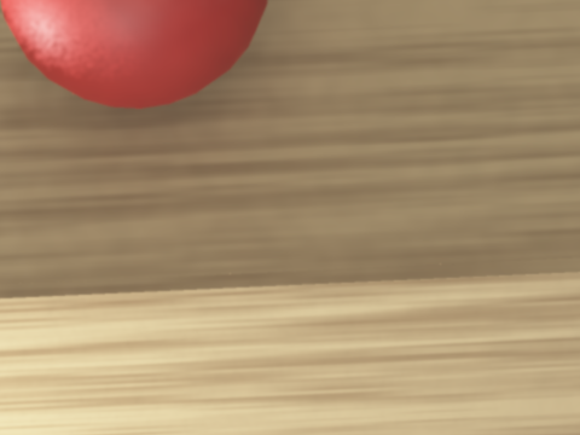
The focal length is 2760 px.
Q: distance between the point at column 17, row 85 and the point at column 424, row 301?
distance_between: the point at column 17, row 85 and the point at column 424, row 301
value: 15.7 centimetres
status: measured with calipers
15.7 centimetres
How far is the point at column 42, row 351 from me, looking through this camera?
91.5 centimetres
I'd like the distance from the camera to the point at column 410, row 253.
89.9 centimetres
